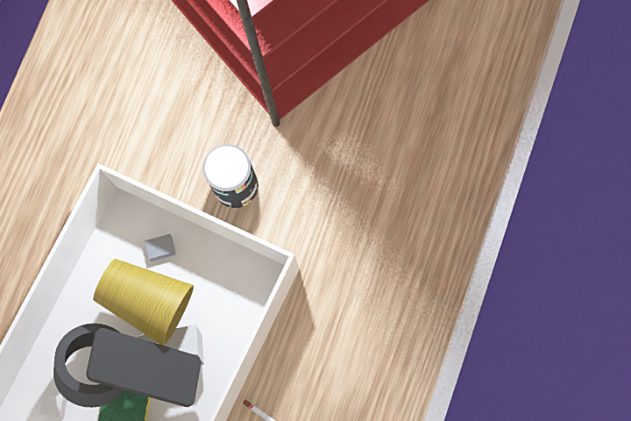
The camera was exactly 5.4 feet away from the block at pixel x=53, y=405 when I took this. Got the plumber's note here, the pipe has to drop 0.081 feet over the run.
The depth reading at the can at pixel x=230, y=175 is 5.4 feet.
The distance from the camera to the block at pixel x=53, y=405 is 5.4 feet.
